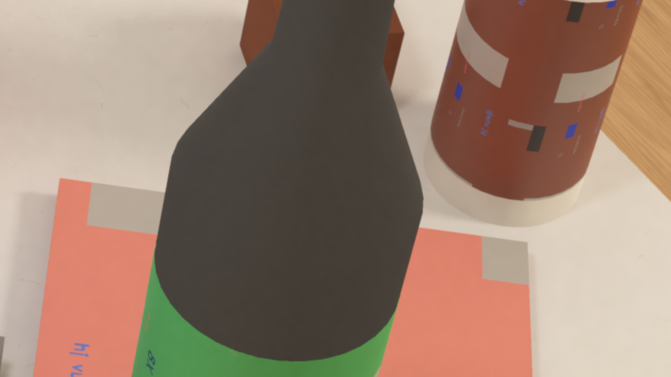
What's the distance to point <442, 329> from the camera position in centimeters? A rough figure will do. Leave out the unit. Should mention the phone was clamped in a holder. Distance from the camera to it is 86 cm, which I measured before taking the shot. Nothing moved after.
86
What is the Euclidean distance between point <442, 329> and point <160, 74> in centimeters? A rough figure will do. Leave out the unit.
14
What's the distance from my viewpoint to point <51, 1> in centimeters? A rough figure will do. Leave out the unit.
95
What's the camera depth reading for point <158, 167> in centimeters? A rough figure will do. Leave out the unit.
90
